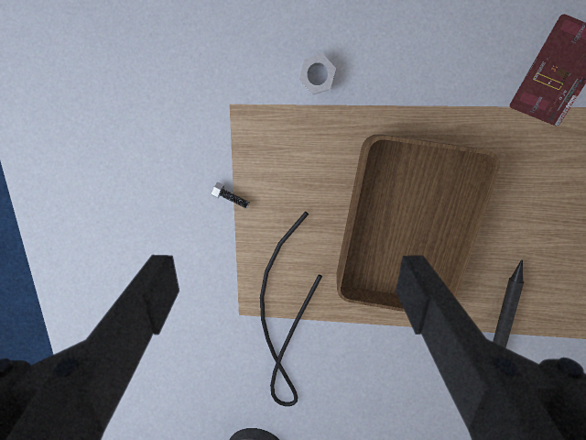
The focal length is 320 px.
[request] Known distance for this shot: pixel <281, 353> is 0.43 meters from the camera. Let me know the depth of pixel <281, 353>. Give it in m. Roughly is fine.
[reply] That's 0.43 meters.
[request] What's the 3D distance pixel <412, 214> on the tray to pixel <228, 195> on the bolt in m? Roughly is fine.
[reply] I get 0.21 meters.
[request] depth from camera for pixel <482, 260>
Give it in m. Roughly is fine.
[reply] Depth: 0.37 meters.
